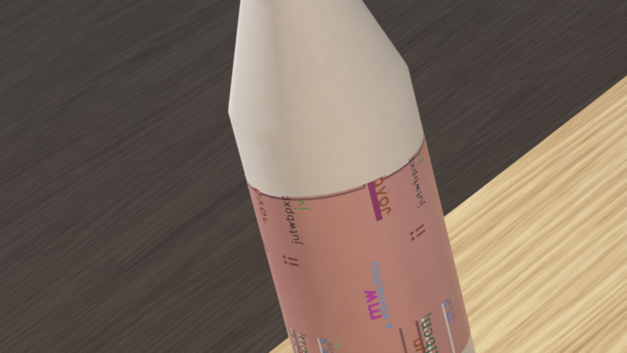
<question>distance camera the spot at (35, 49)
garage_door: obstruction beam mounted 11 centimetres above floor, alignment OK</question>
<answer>About 396.4 centimetres.</answer>
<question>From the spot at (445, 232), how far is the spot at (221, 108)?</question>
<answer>About 270.8 centimetres.</answer>
